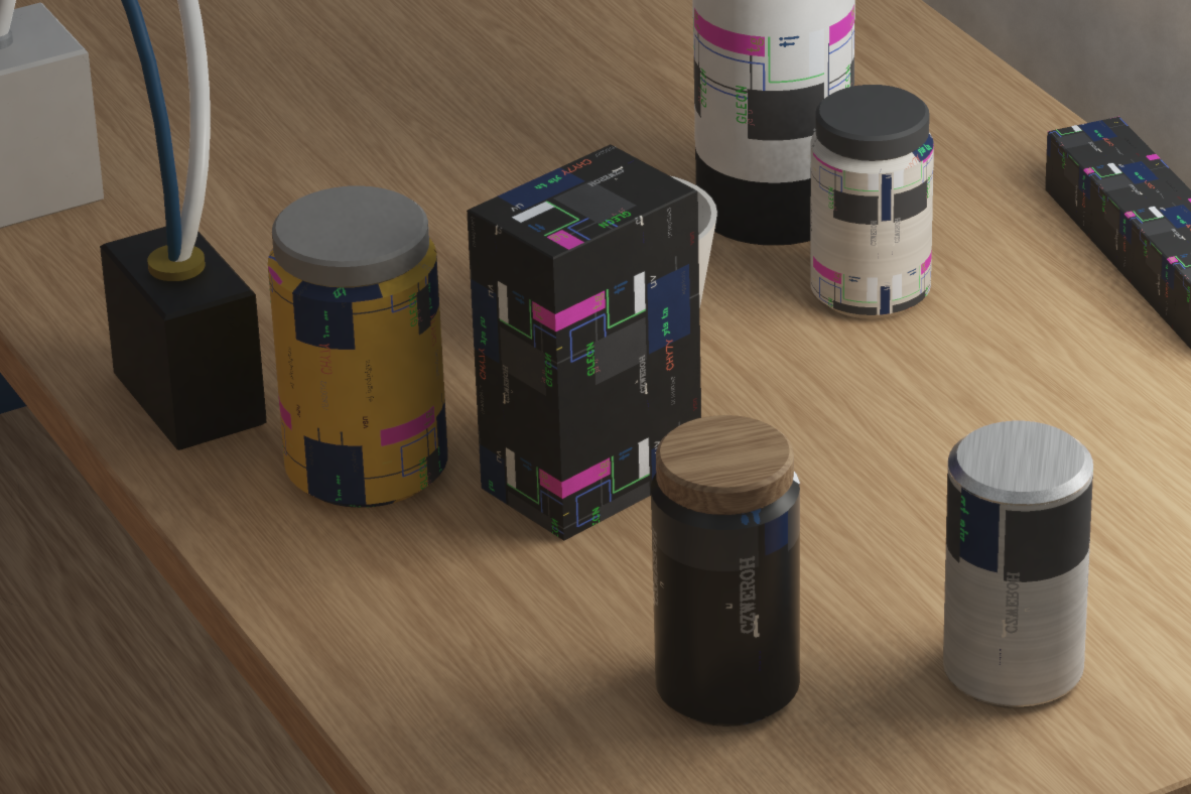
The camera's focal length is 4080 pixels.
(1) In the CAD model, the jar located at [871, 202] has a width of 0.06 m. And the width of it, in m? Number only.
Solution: 0.06
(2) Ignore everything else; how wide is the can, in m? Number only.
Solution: 0.06
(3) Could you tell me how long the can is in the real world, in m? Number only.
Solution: 0.12
